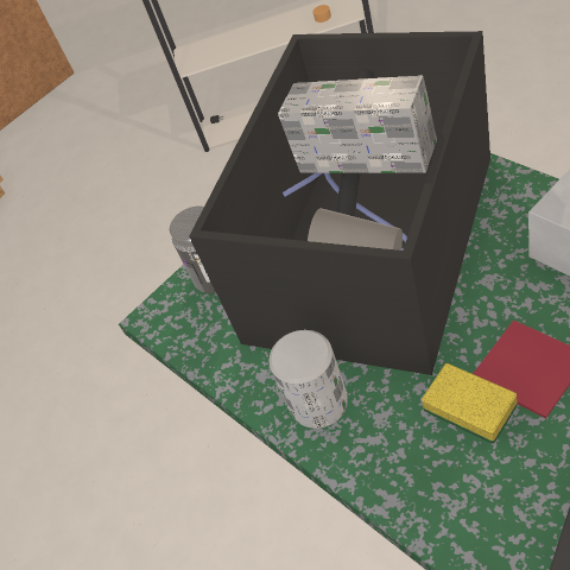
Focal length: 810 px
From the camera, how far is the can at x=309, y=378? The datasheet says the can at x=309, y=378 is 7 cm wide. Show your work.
True span = 7.0 cm (from the question)
Opposite edges: (280, 389), (337, 369)
Span in the image = sqrt((337 - 280)^2 + (389 - 369)^2) = 60 px
Depth = focal length * true span / span in the image = 810 * 7.0 / 60 = 94.5 cm
